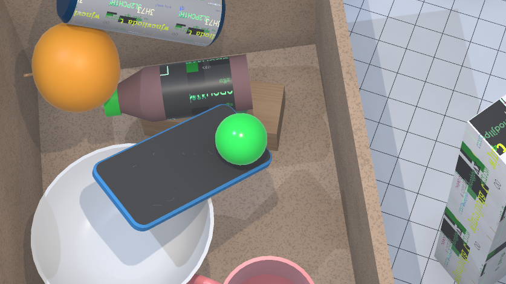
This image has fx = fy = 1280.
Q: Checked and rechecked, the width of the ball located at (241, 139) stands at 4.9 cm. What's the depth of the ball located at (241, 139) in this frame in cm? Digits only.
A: 121.3
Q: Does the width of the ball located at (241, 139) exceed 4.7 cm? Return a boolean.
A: True
